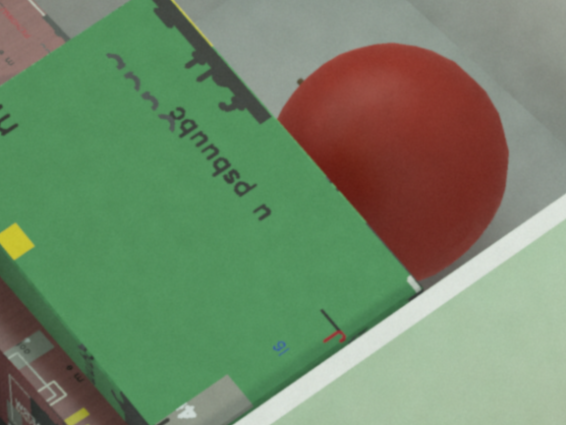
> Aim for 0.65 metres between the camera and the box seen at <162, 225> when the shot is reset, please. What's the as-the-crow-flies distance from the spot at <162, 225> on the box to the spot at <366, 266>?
0.07 metres.
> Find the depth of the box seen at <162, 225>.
1.34 metres.
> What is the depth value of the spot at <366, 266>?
1.33 metres.
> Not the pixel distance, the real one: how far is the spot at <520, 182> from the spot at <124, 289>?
0.23 metres.
